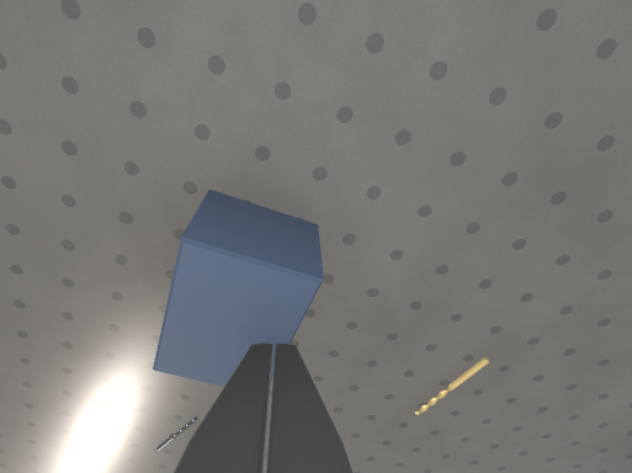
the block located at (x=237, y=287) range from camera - 10.5 cm.
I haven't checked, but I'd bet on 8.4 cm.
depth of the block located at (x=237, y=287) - 10.5 cm.
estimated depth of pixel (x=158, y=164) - 12.1 cm.
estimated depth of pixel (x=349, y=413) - 20.8 cm.
